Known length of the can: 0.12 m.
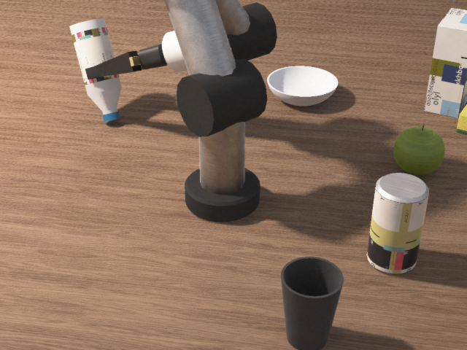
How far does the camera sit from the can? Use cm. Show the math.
True size ~ 12.0 cm (given)
Opposite edges: (390, 273), (404, 173)
Apparent size = sqrt((404 - 390)**2 + (273 - 173)**2) = 101 px
Focal length ~ 720 px
Depth = focal length * true size / apparent size = 720 * 12.0 / 101 = 85.5 cm
